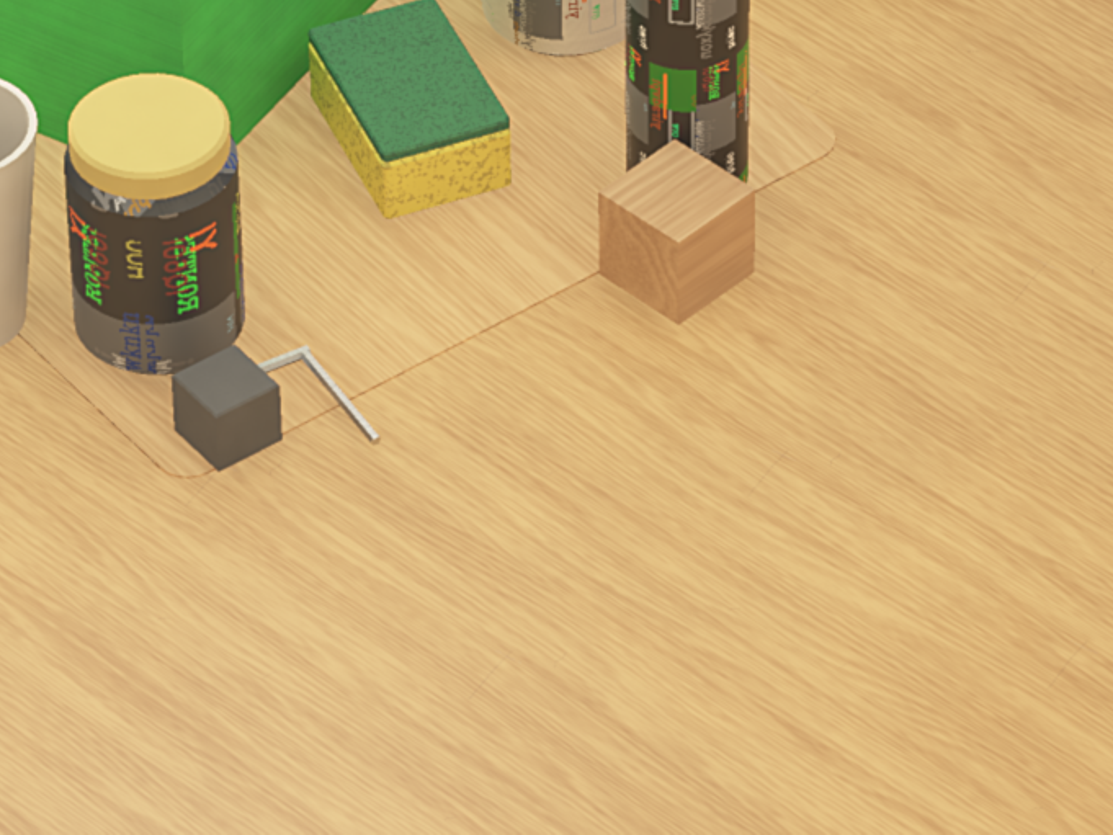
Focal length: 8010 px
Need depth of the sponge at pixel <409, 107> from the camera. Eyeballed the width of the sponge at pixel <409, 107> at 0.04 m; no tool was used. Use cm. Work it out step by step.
True size ≈ 6.8 cm
Opposite edges: (342, 148), (476, 67)
Apparent size = sqrt((476 - 342)^2 + (148 - 67)^2) = 157 px
Depth = focal length * true size / apparent size = 8010 * 6.8 / 157 = 346.9 cm
